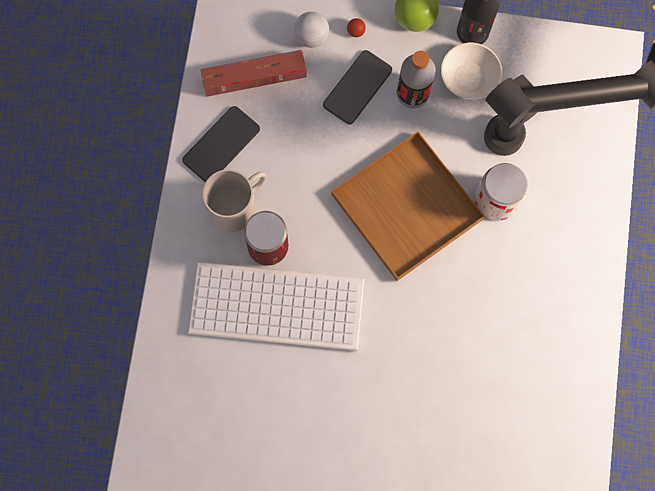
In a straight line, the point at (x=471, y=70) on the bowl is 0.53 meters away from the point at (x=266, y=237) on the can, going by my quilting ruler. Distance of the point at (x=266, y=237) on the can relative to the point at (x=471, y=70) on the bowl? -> It comes to 0.53 meters.
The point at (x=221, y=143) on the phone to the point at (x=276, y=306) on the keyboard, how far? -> Straight line: 0.33 meters.
